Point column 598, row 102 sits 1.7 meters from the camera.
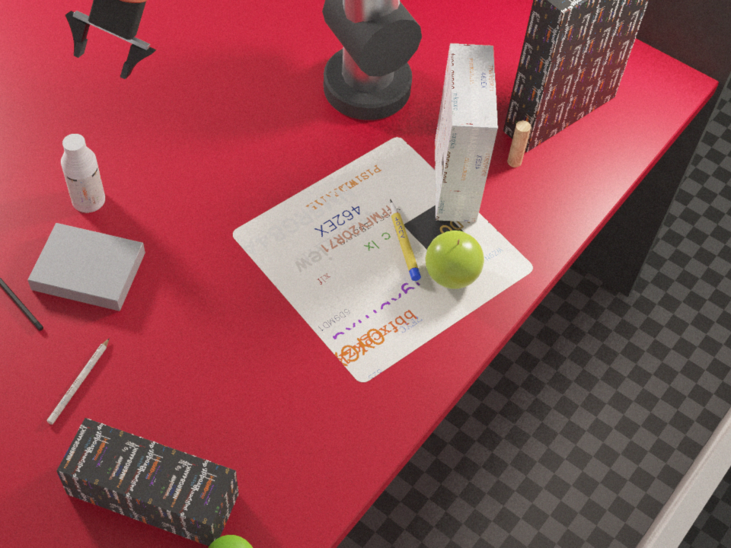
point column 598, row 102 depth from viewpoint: 1.7 meters
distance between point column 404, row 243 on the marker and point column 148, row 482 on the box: 0.5 meters
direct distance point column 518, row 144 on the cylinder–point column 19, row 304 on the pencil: 0.7 meters
